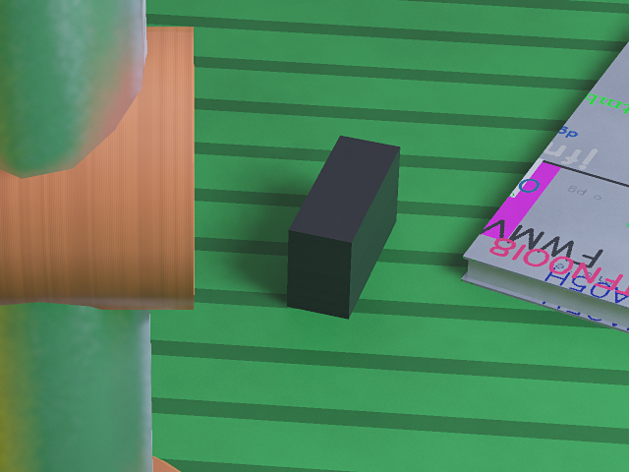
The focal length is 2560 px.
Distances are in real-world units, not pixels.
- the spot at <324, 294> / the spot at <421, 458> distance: 8.4 cm.
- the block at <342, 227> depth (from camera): 89.4 cm.
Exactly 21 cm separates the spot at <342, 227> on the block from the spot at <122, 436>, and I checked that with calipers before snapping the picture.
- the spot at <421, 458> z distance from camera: 88.6 cm.
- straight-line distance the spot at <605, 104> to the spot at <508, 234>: 10.3 cm.
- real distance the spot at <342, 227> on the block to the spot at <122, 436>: 21 cm.
